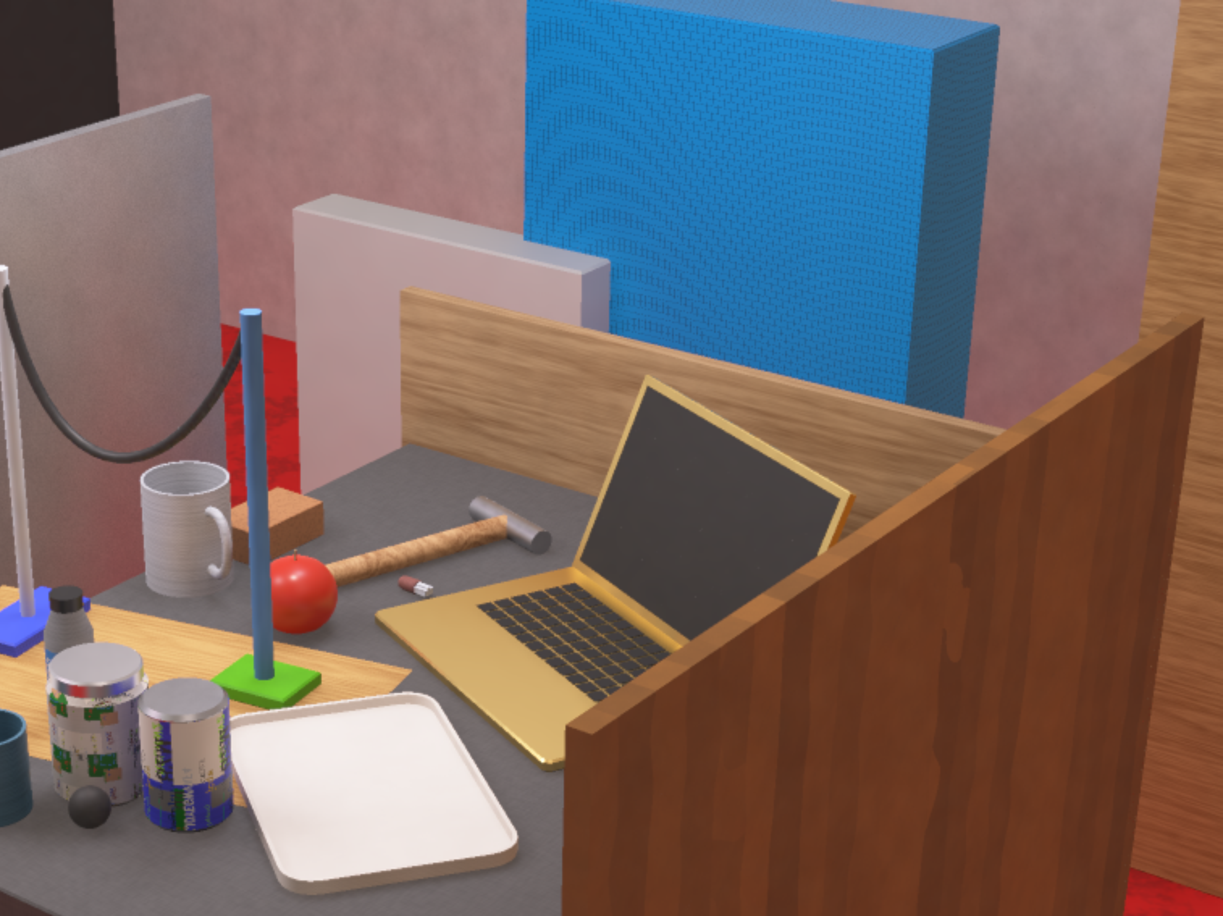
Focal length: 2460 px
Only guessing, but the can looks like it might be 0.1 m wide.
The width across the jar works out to 0.07 m.
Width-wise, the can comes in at 0.07 m.
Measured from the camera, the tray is 2.08 m away.
